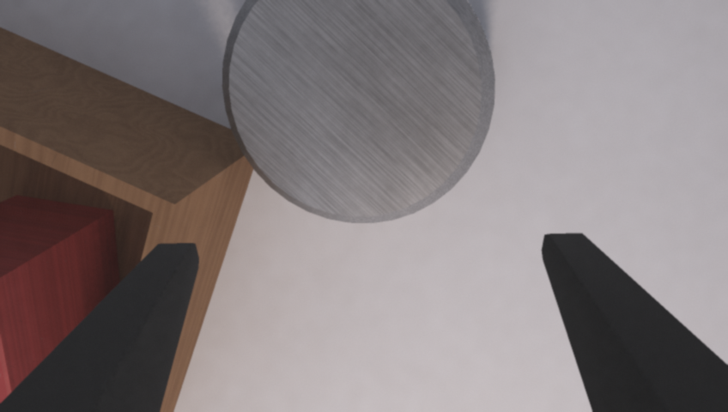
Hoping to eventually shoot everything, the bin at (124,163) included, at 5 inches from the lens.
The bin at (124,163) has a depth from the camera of 6 inches.
